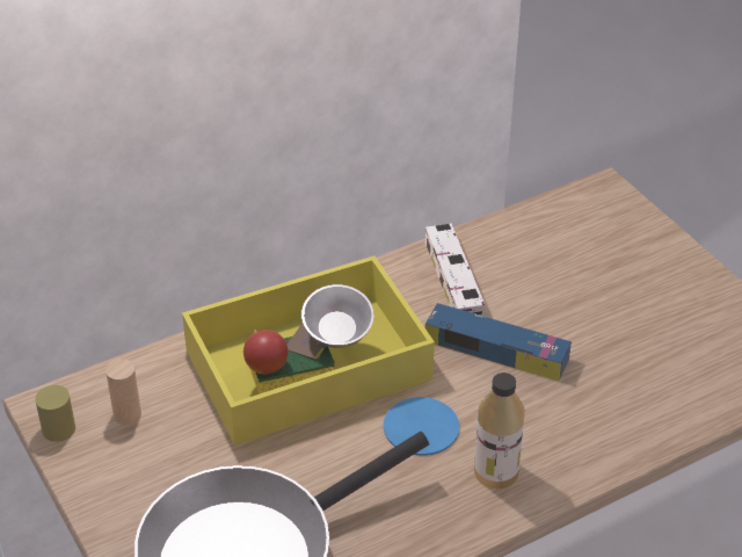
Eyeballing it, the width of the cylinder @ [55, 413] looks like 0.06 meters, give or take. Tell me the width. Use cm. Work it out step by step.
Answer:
Distance from the camera ≈ 195.9 cm
Endpoints: (38, 416), (72, 409)
Size in pixels = √((72 − 38)² + (416 − 409)²) = 35 px
Focal length ≈ 1460 px
True size = distance from the camera × size in pixels / focal length = 195.9 × 35 / 1460 = 4.7 cm
